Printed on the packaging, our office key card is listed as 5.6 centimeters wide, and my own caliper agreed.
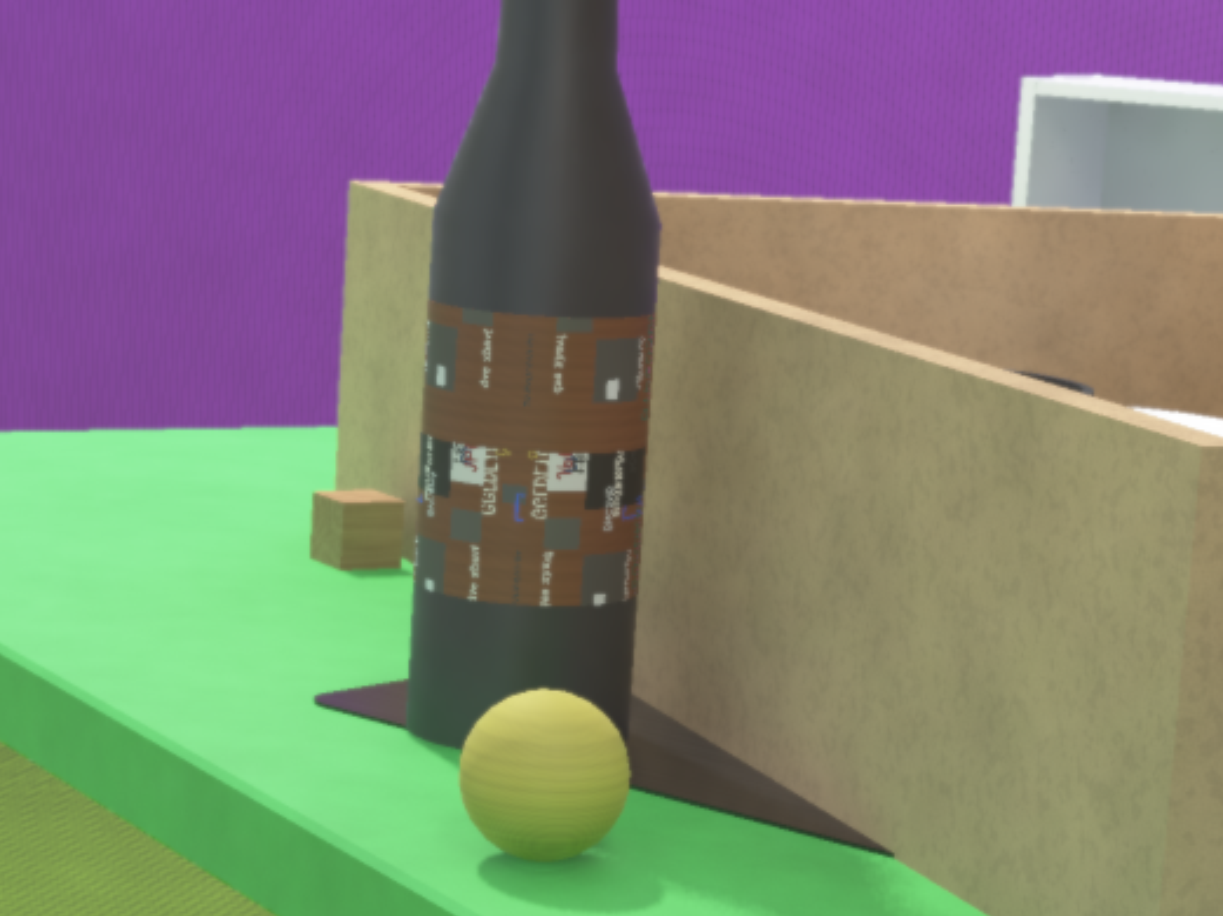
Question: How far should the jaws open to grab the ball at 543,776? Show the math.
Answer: Distance from the camera ≈ 82.7 cm
Edges: (461, 776), (627, 776)
Span in pixels = 627 - 461 = 166 px
Focal length ≈ 3600 px
Real span = distance from the camera * span in pixels / focal length = 82.7 * 166 / 3600 = 3.8 cm
